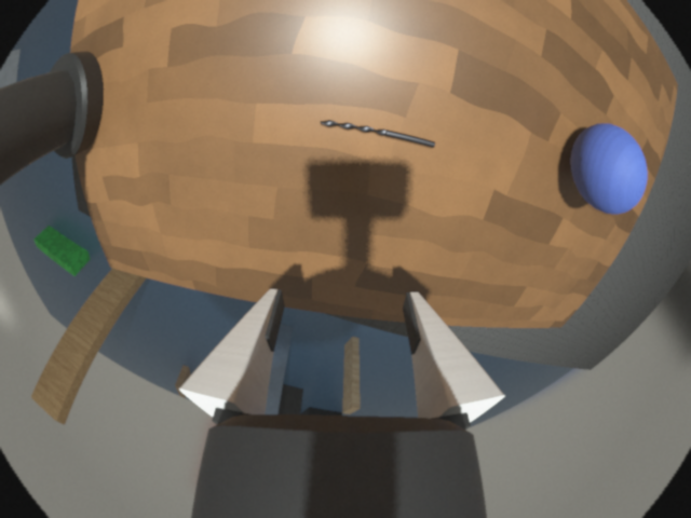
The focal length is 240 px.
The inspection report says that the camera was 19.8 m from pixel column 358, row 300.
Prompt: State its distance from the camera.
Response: Roughly 19.8 cm. The 19.8 m figure must have the wrong number or unit.

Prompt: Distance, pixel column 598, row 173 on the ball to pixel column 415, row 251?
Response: 13.7 cm

